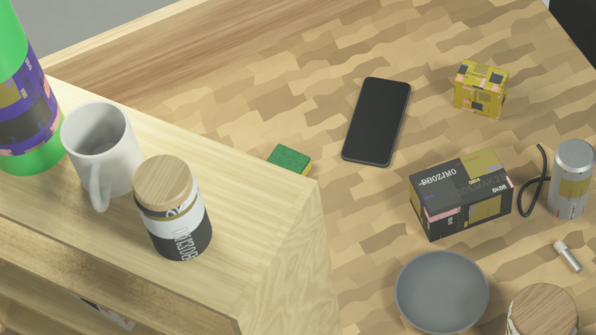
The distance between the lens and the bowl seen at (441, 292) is 157.9 centimeters.
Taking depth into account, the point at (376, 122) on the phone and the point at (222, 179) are 57.9 centimeters apart.
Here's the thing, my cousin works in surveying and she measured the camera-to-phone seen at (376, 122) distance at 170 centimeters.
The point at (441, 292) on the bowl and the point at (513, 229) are 13.8 centimeters apart.
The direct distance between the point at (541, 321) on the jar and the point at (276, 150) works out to 46.7 centimeters.
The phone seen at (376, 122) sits 170 centimeters from the camera.
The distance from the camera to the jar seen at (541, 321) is 141.2 centimeters.
